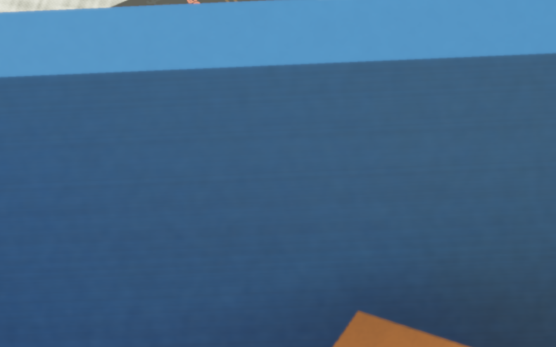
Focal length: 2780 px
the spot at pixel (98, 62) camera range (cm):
41
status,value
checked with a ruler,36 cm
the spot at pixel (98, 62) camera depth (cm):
36
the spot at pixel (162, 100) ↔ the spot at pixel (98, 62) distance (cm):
1
